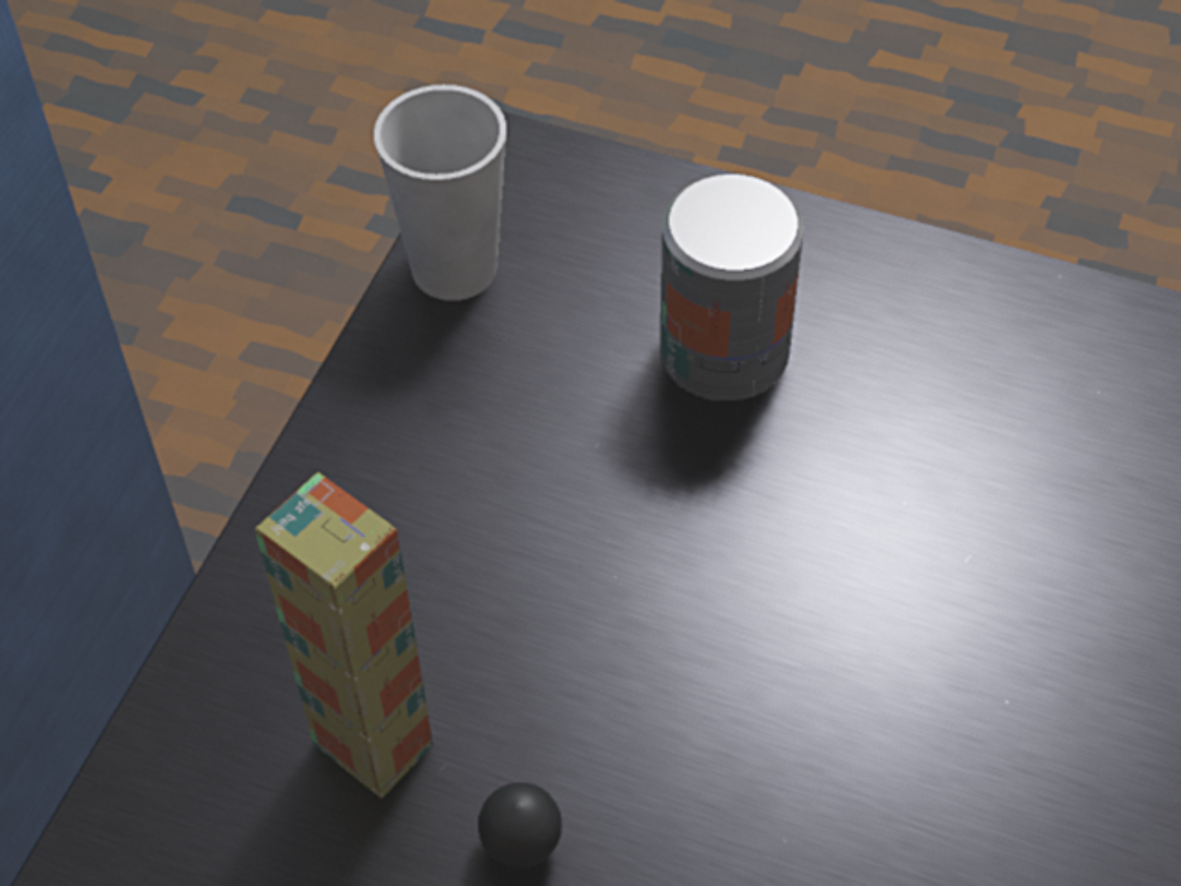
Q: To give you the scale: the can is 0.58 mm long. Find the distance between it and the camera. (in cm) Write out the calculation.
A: 0.58 mm can't be right, so I'll go by the picture.
Physical size ≈ 12.5 cm
Endpoints: (728, 399), (733, 176)
Size in the image = √((733 − 728)² + (399 − 176)²) = 223 px
Focal length ≈ 1950 px
Distance = focal length × physical size / size in the image = 1950 × 12.5 / 223 = 109.3 cm
